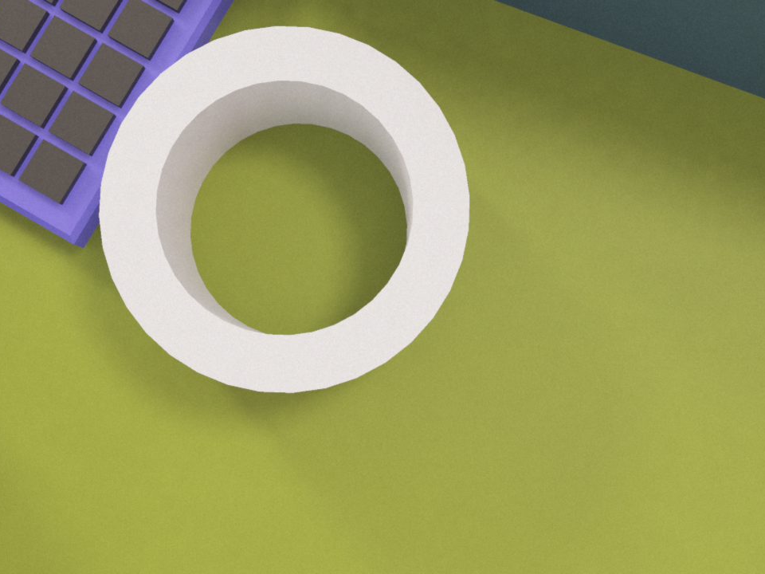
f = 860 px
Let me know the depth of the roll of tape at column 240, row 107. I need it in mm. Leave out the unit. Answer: 273
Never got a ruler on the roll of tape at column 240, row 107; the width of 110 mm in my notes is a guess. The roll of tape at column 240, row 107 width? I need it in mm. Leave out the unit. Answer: 109
